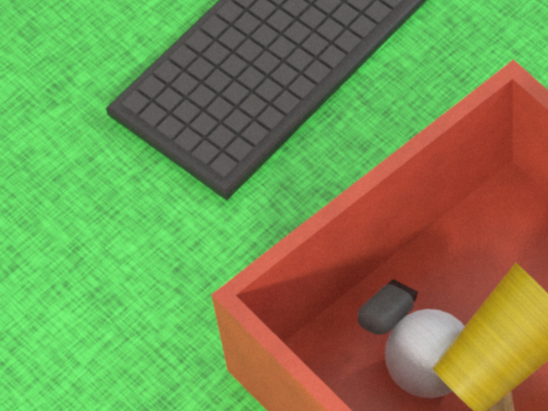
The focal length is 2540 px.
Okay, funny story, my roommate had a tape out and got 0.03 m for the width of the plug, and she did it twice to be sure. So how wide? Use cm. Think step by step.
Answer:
Physical size ≈ 3.0 cm (as stated)
No estimate is needed, so the answer is 3.0 cm.
